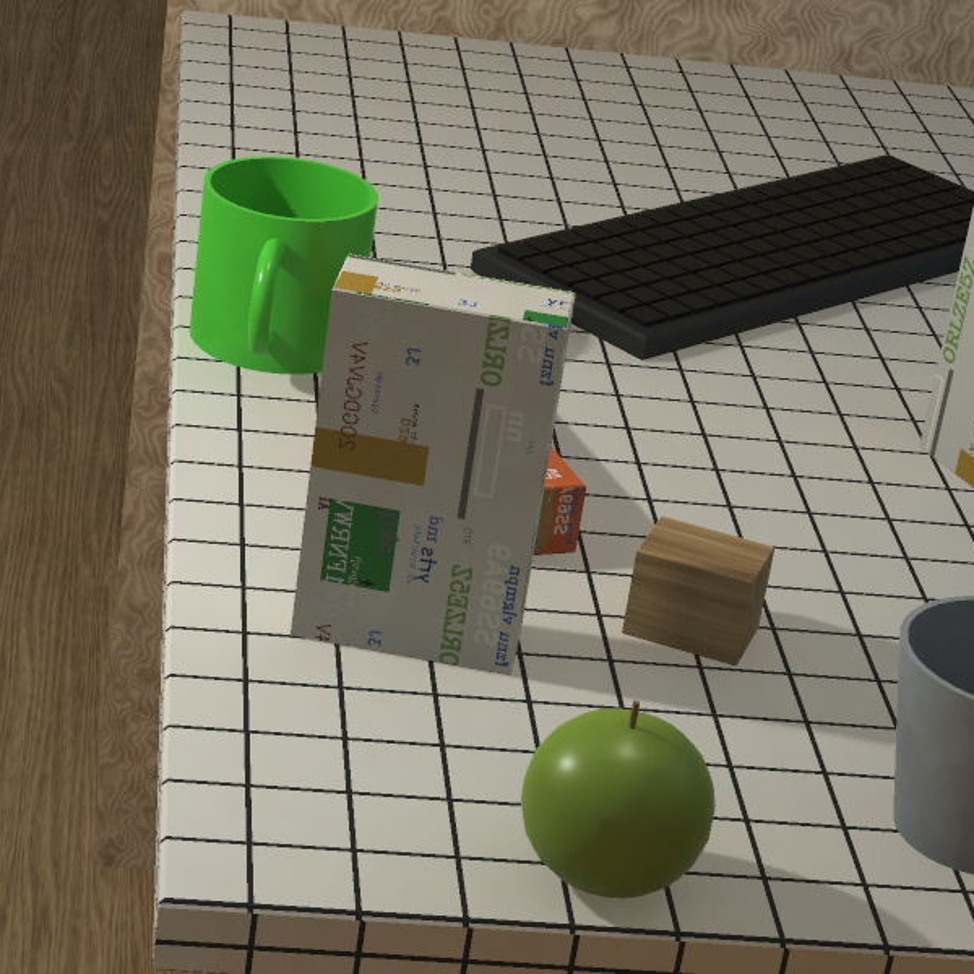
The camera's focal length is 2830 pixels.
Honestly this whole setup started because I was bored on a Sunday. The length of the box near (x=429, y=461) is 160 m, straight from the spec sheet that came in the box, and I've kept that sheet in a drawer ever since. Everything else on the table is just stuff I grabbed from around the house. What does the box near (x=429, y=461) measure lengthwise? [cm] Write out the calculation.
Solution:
160 m can't be right, so I'll go by the picture.
Distance from the camera ≈ 113.3 cm
Opposite edges: (395, 653), (456, 273)
Apparent size = √((456 - 395)² + (653 - 273)²) = 385 px
Actual size = distance from the camera · apparent size / focal length = 113.3 · 385 / 2830 = 15.4 cm
